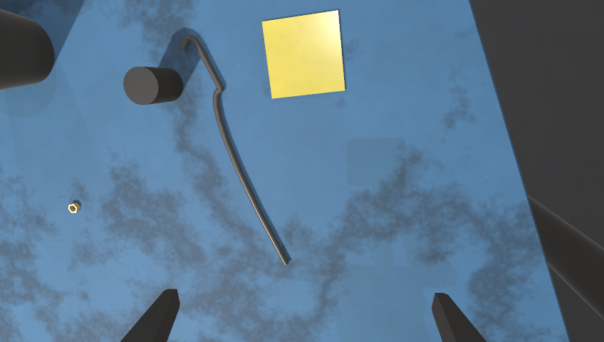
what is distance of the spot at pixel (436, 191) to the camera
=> 348 millimetres
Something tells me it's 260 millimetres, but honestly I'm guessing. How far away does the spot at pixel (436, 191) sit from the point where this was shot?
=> 348 millimetres
